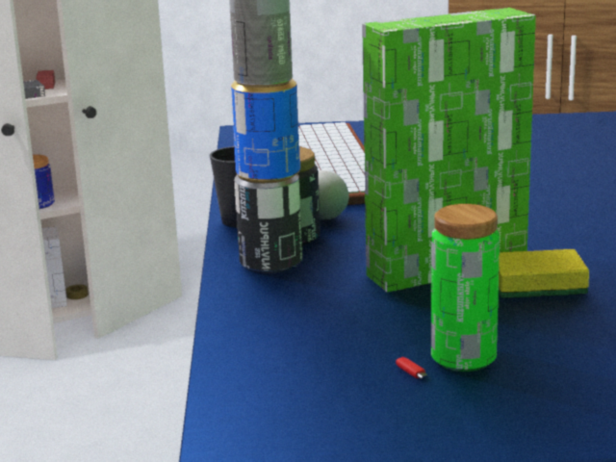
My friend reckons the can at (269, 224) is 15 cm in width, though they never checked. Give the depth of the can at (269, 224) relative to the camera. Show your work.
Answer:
True span ≈ 7.1 cm
Endpoints: (238, 224), (300, 222)
Span in pixels = √((300 − 238)² + (224 − 222)²) = 62 px
Focal length ≈ 1150 px
Distance = focal length × true span ÷ span in pixels = 1150 × 7.1 ÷ 62 = 131.7 cm
